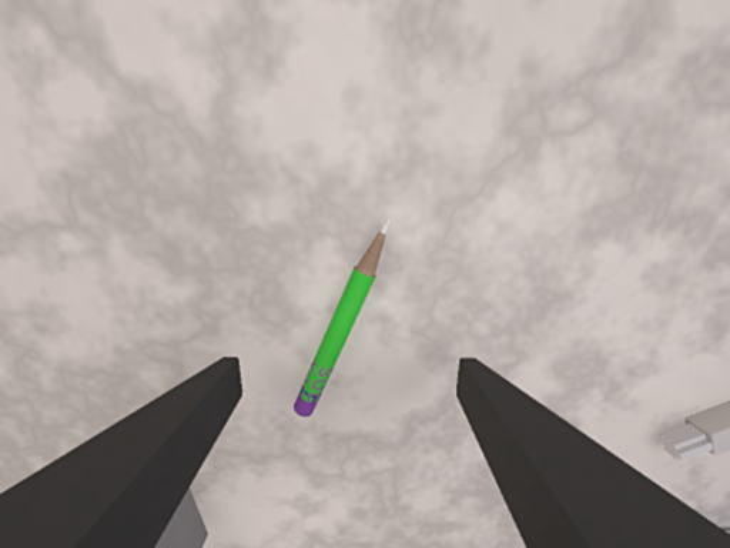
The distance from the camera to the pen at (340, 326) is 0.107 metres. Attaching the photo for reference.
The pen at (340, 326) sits 0.107 metres from the camera.
